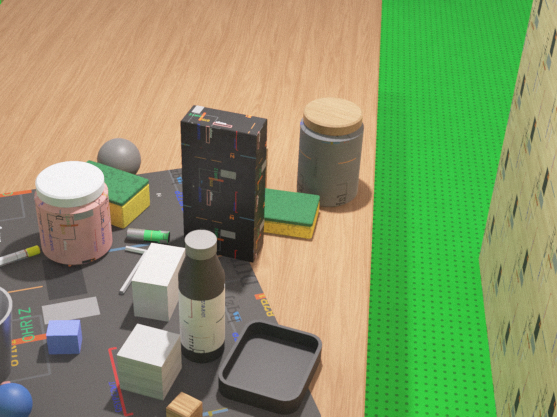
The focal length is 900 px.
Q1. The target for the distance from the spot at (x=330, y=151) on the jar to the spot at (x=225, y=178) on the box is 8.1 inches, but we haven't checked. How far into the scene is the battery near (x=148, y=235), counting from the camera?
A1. about 42.1 inches

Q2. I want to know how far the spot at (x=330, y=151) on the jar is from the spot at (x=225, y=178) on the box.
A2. about 6.4 inches

